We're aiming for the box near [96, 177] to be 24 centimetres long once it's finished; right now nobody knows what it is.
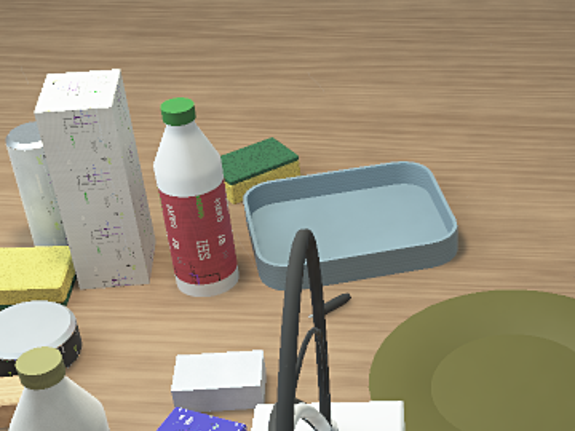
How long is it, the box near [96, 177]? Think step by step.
Distance: about 112.4 cm
Edge pixels: (73, 72), (117, 286)
Apparent size = sqrt((117 - 73)^2 + (286 - 72)^2) = 218 px
Focal length: about 1180 px
Actual size = distance * apparent size / focal length = 112.4 * 218 / 1180 = 20.8 cm
